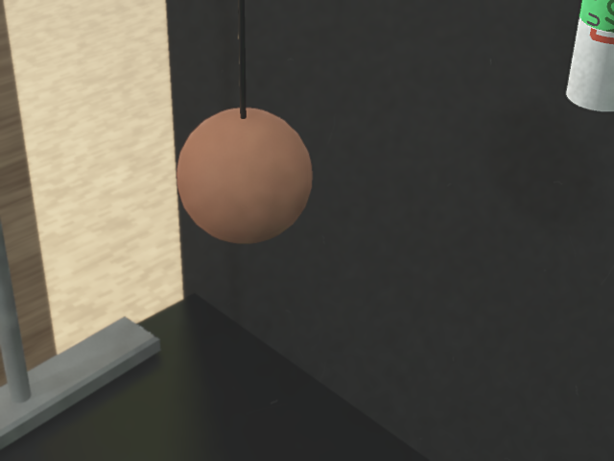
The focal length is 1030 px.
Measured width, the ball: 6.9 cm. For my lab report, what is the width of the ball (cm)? 6.9
